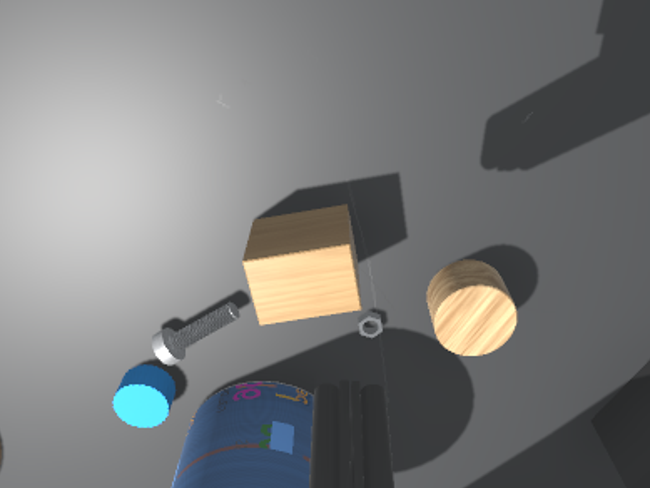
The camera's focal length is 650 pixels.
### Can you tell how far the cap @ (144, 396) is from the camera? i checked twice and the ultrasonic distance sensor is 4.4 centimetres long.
28 centimetres.

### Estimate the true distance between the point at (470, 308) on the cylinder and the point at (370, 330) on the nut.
4.9 centimetres.

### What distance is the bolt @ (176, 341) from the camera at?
27.2 centimetres.

